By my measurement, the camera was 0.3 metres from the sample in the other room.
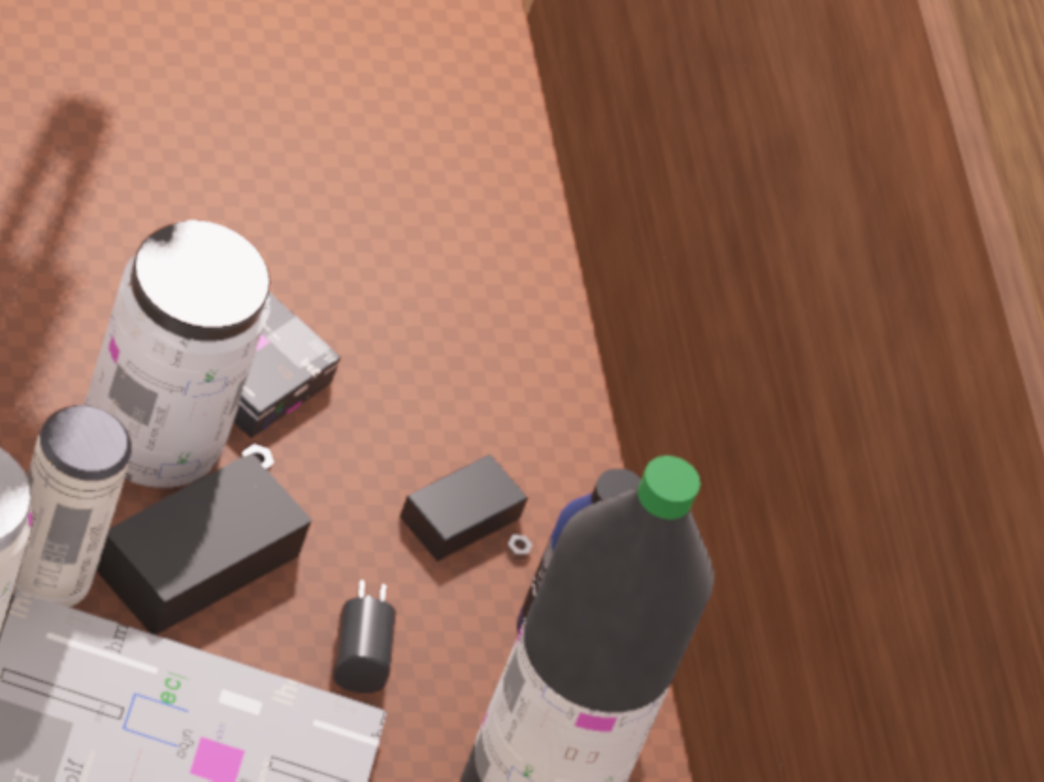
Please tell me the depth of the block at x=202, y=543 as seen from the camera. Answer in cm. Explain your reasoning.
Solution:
Actual size: about 6.6 cm
Edges: (175, 493), (230, 592)
Size in the image = sqrt((230 - 175)^2 + (592 - 493)^2) = 113 px
Focal length: about 5620 px
Distance from the camera = focal length * actual size / size in the image = 5620 * 6.6 / 113 = 328.2 cm
